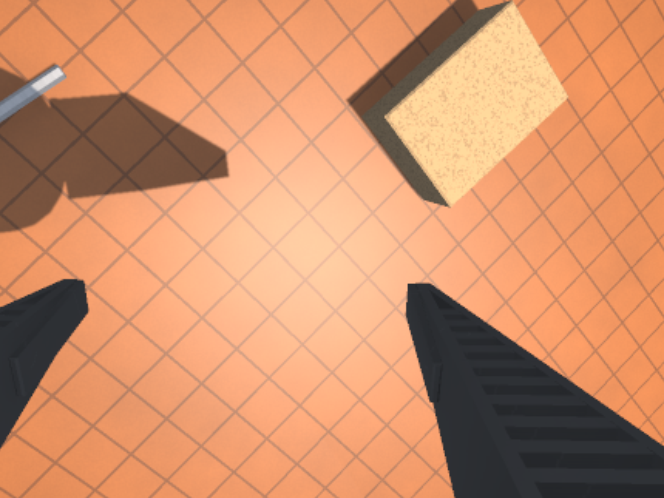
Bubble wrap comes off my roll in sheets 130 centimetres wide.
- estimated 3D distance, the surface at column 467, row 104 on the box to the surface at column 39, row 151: 14 centimetres
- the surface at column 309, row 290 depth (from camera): 23 centimetres
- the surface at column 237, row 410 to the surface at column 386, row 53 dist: 15 centimetres
